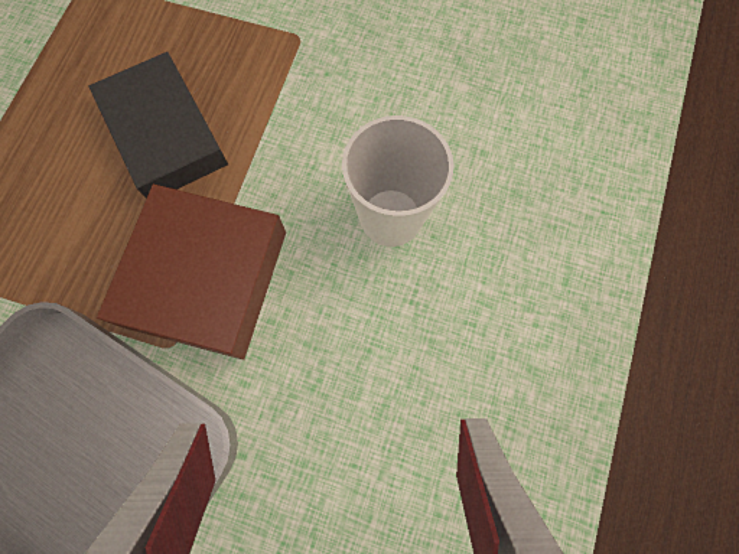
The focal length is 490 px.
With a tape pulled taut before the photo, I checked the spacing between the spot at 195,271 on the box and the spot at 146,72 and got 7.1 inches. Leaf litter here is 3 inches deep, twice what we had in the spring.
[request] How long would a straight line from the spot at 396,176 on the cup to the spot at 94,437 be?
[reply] 11.1 inches
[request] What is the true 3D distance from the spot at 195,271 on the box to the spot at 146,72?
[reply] 7.1 inches
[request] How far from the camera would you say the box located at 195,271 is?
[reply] 13.1 inches
